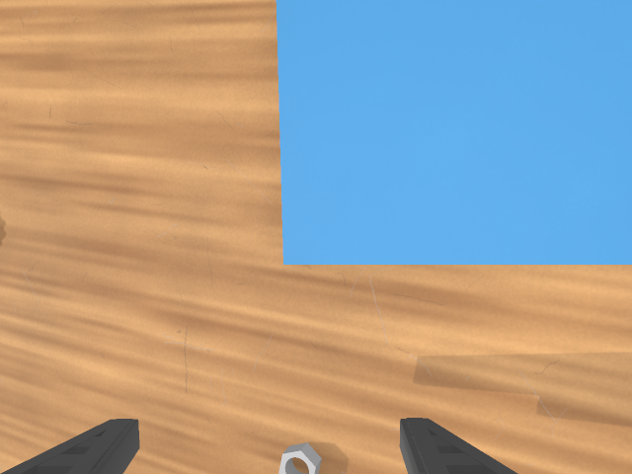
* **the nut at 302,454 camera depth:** 12cm
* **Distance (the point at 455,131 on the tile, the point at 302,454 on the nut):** 9cm
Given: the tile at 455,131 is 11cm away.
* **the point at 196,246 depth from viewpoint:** 14cm
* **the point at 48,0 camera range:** 16cm
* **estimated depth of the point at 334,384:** 13cm
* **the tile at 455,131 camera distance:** 11cm
